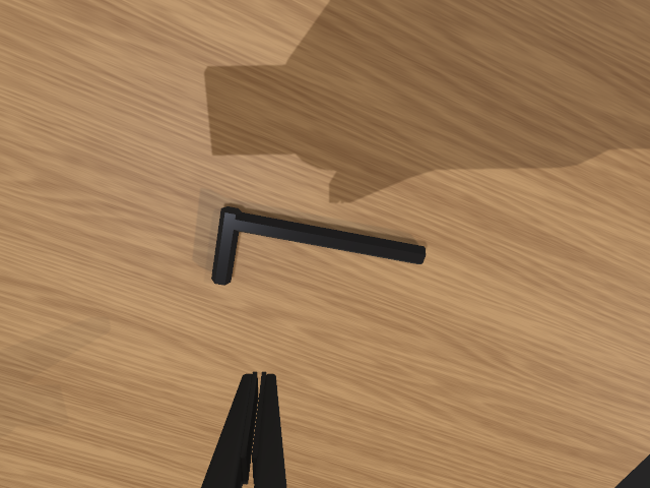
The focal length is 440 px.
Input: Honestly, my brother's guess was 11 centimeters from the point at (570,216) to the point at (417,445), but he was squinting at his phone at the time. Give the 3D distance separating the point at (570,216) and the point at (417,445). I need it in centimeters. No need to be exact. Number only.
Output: 14
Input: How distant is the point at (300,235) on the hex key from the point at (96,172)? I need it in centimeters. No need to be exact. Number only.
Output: 9
